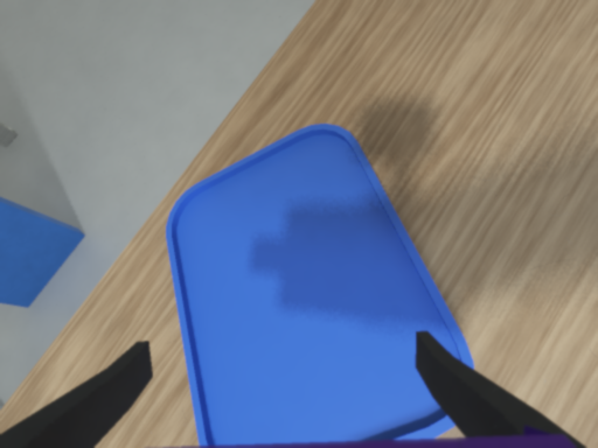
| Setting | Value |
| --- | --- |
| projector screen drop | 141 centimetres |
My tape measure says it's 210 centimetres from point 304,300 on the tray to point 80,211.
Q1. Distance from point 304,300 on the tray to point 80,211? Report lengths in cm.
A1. 210 centimetres.

